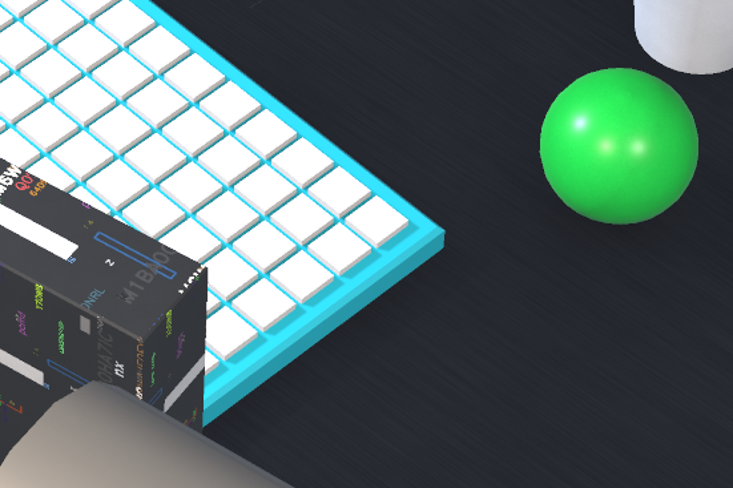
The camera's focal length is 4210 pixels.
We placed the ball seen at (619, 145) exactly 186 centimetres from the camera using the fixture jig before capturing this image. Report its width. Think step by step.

Depth ≈ 186.0 cm, as given
Endpoints: (540, 146), (697, 146)
Size in pixels = 697 - 540 = 157 px
Actual size = depth * size in pixels / focal length = 186.0 * 157 / 4210 = 6.9 cm
